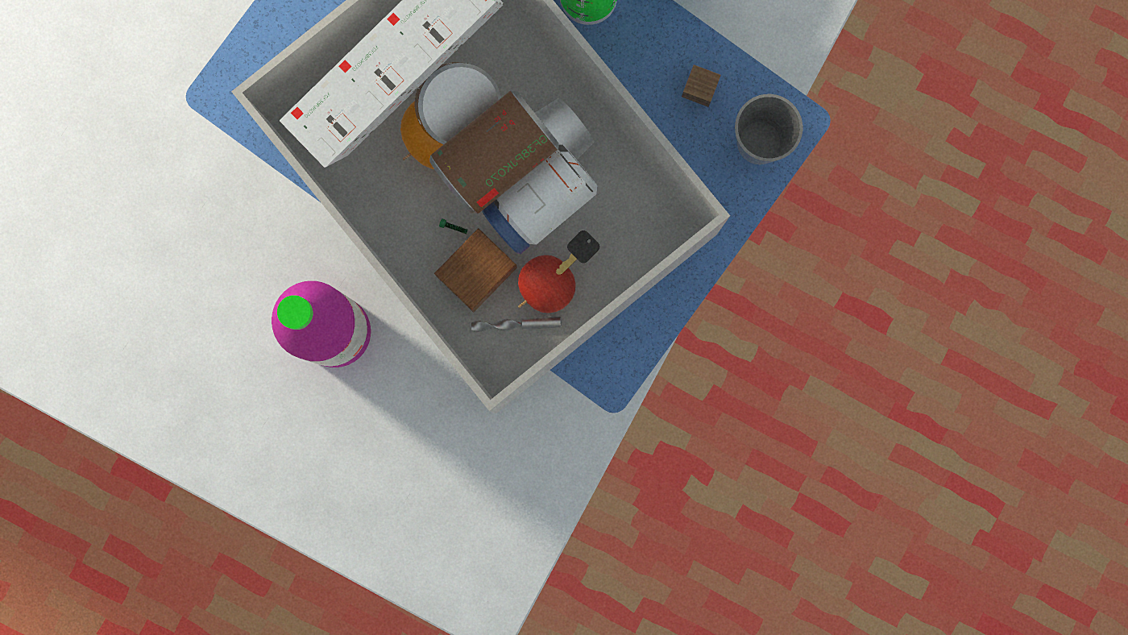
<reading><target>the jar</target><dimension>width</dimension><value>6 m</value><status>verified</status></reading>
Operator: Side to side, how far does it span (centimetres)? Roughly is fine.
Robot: I think there's been a mix-up: it looks like 6cm, not 6 m.
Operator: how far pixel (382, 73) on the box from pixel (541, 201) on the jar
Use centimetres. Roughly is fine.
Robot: 22cm
